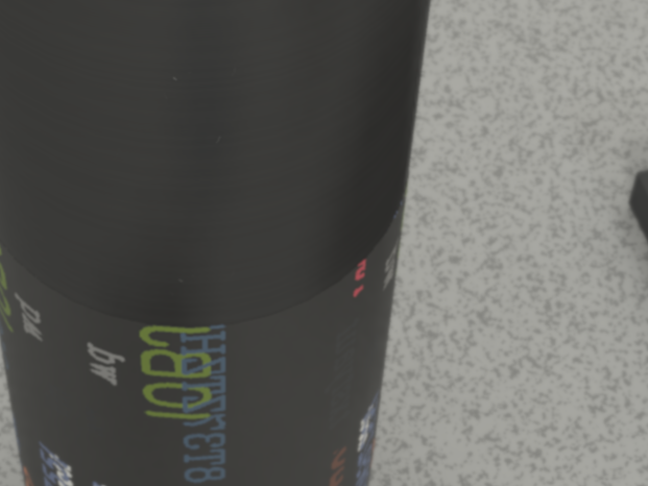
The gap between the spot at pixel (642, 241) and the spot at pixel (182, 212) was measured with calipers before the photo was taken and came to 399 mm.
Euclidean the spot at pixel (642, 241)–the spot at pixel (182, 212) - 399 mm.
